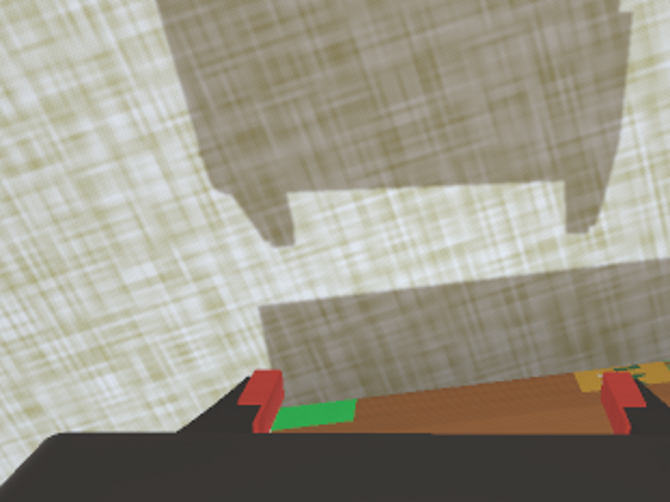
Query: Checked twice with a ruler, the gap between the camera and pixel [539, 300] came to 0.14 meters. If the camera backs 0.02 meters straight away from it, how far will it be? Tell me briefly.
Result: That comes to 0.16 meters.
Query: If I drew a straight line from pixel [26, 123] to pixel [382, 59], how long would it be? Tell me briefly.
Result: I get 0.077 meters.
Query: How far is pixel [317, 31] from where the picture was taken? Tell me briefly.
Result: 0.124 meters.
